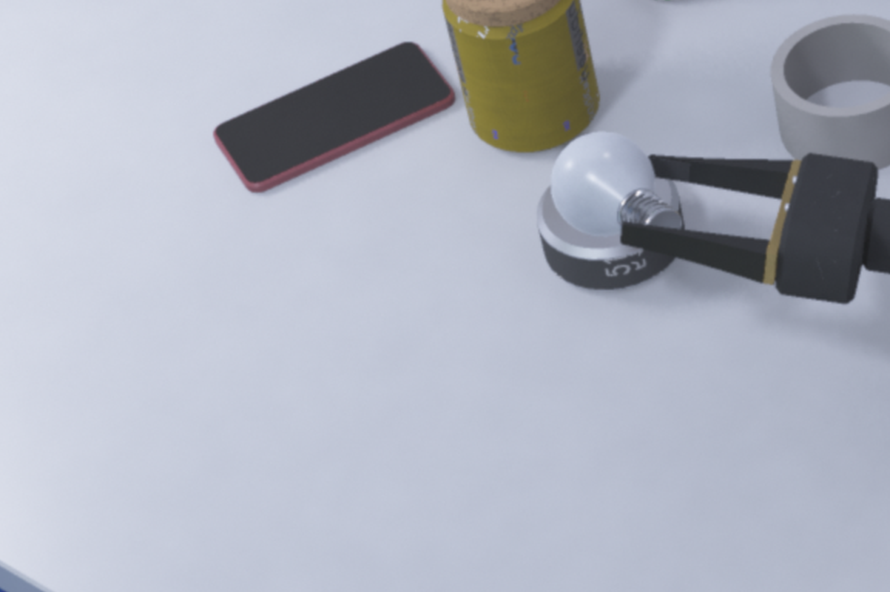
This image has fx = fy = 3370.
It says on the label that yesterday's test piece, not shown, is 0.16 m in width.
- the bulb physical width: 0.06 m
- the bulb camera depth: 1.83 m
